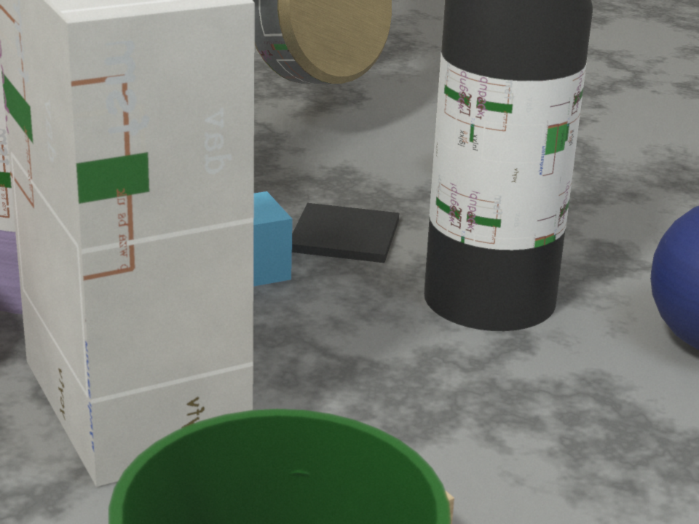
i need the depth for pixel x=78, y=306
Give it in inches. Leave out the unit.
17.7

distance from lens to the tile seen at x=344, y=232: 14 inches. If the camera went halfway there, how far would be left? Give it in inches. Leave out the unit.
7

